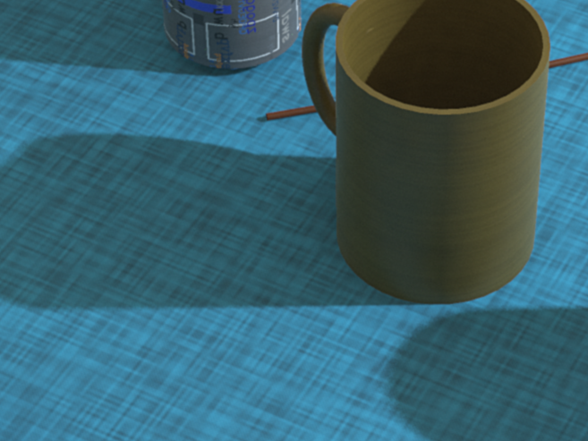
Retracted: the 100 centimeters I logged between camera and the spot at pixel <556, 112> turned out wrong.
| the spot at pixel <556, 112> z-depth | 109.8 centimeters |
